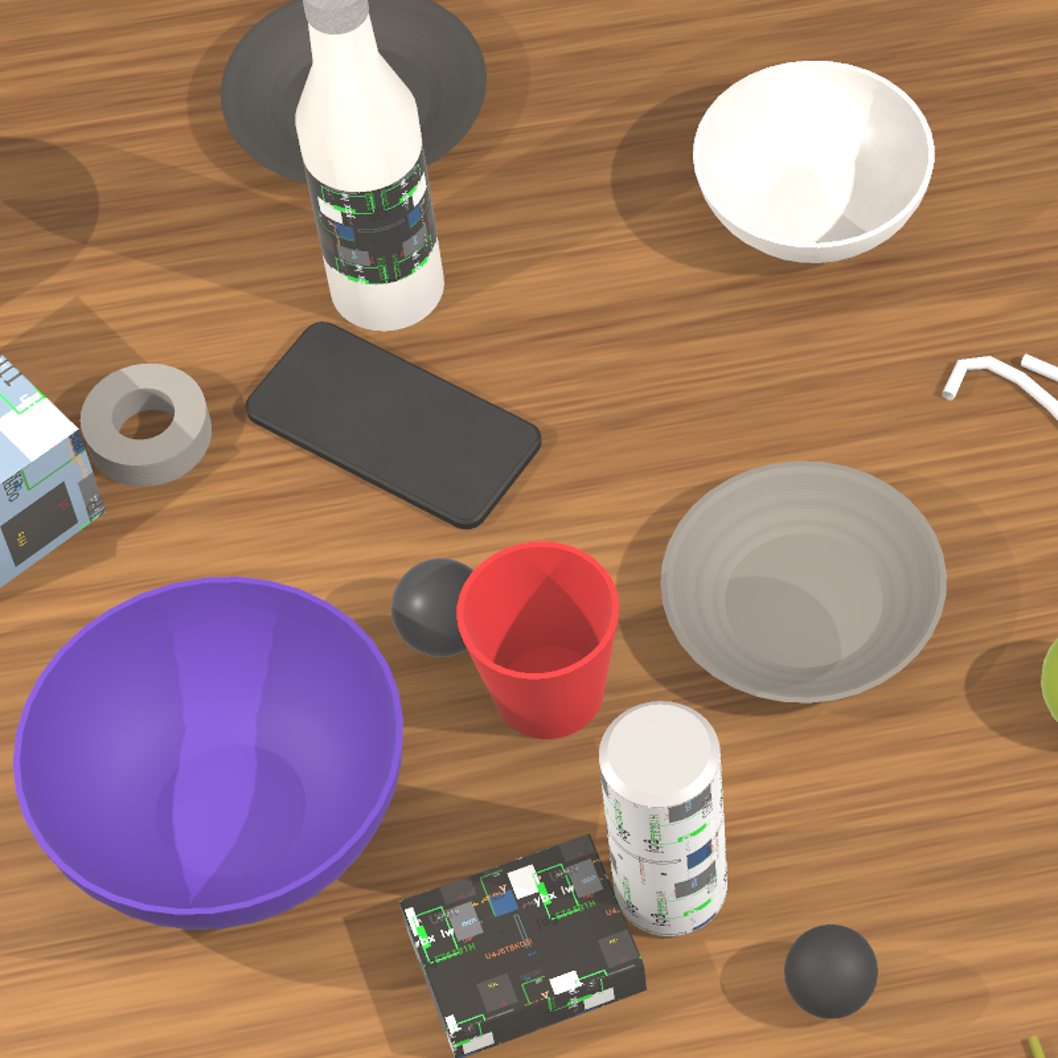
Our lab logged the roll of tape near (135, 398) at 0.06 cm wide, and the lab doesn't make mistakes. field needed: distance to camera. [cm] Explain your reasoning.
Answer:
0.06 cm can't be right, so I'll go by the picture.
Real size ~ 6.3 cm
Edges: (86, 444), (205, 405)
Size in the image = sqrt((205 - 86)**2 + (444 - 405)**2) = 125 px
Focal length ~ 3310 px
Distance = focal length * real size / size in the image = 3310 * 6.3 / 125 = 166.8 cm
